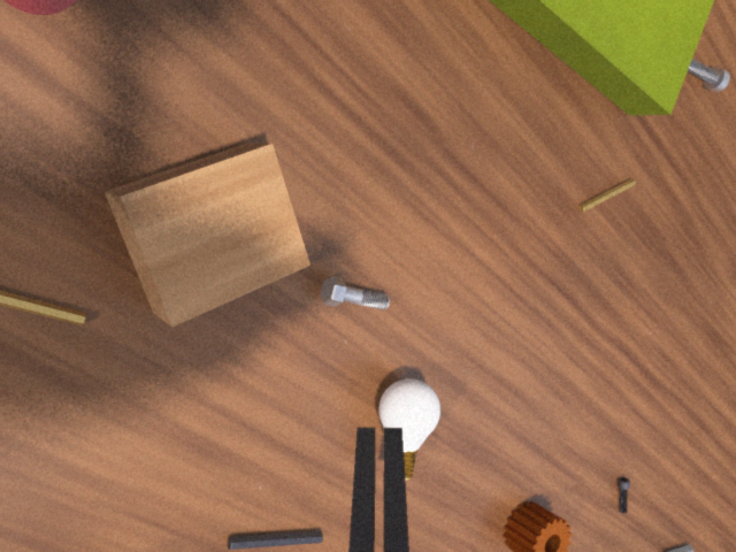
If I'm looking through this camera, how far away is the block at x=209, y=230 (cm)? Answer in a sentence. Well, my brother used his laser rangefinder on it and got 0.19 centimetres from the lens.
That 0.19 centimetres doesn't fit this picture. I'd estimate 21.5 centimetres.
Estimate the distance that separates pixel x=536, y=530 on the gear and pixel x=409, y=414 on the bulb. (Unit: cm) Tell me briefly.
About 10.3 centimetres, straight-line.
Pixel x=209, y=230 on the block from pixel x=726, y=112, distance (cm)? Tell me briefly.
Roughly 29.1 centimetres in a straight line.
